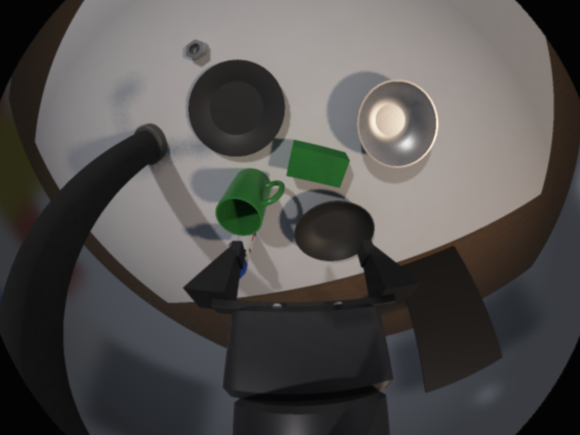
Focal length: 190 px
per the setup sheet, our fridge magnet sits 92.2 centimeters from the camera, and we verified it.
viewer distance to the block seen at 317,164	29.9 centimeters
